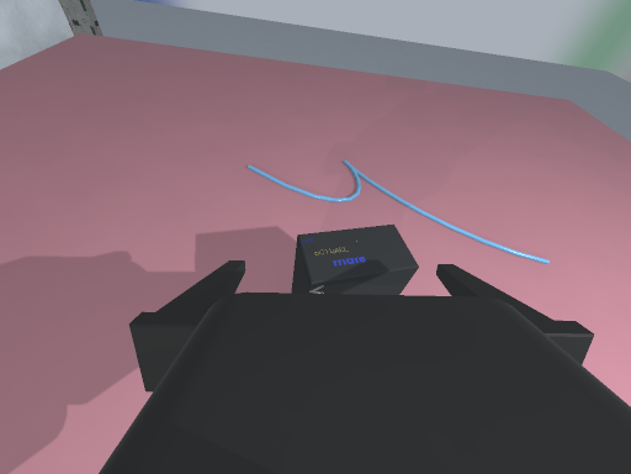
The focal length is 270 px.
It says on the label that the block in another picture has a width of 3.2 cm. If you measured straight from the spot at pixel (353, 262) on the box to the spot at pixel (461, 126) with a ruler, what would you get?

45.2 cm

